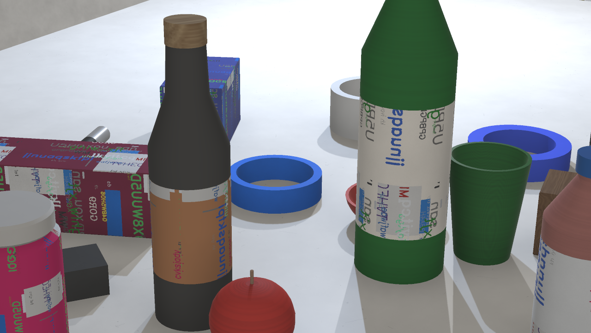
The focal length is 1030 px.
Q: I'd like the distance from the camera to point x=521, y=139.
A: Point x=521, y=139 sits about 44.3 in away.
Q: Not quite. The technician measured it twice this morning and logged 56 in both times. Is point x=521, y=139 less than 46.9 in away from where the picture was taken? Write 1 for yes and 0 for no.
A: 0
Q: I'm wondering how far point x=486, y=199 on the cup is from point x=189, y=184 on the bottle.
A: 13 in
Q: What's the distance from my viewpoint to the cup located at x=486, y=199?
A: Depth: 42 in.
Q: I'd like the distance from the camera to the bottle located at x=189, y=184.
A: That's 36.1 in.
